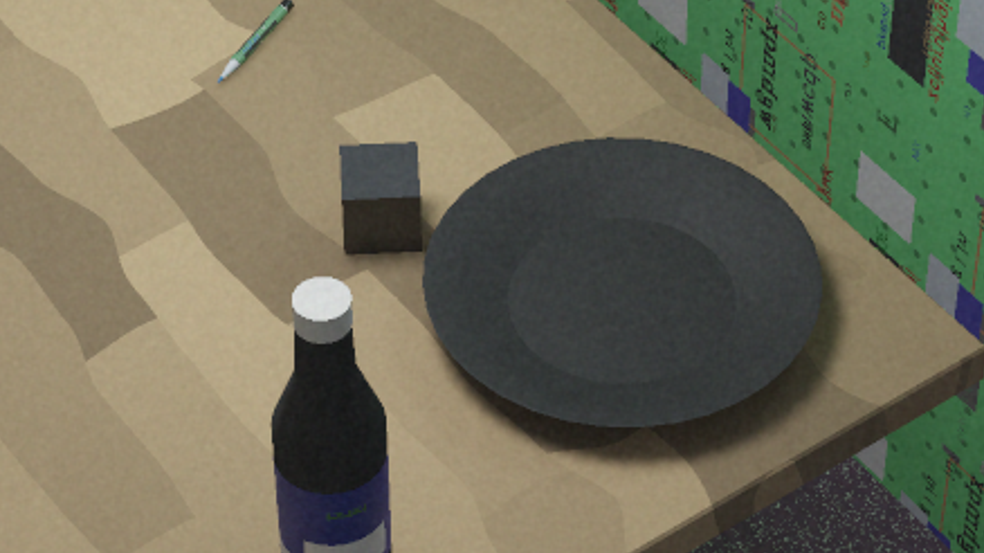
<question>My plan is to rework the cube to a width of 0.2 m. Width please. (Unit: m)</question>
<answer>about 0.05 m</answer>
